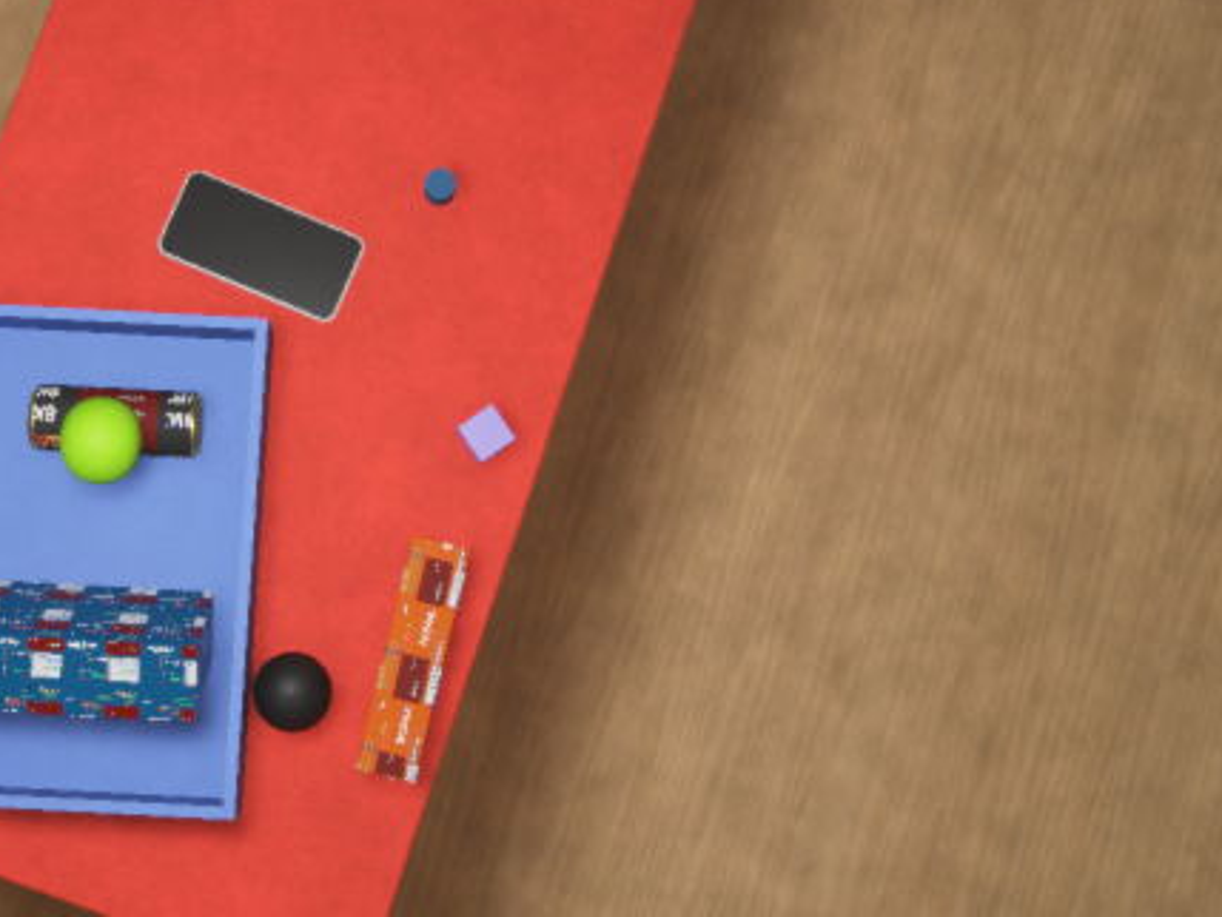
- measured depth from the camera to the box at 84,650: 1.55 metres
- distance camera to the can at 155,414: 1.65 metres
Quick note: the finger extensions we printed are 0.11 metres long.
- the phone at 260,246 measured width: 0.08 metres
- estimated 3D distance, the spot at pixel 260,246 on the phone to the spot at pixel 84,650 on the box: 0.36 metres
